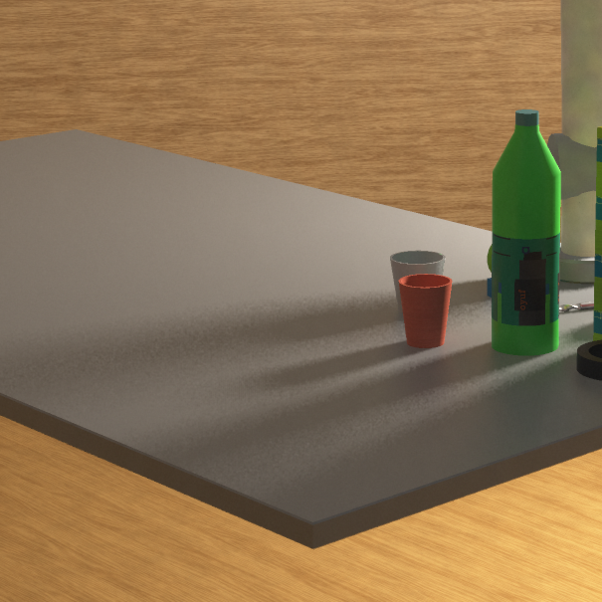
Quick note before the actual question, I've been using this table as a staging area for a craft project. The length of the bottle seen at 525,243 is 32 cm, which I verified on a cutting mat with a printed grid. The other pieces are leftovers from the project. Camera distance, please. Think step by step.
Physical size ≈ 32.0 cm (given)
Edge pixels: (524, 355), (527, 109)
Size in the image = sqrt((527 - 524)^2 + (355 - 109)^2) = 246 px
Focal length ≈ 2120 px
Depth = focal length * physical size / size in the image = 2120 * 32.0 / 246 = 275.8 cm
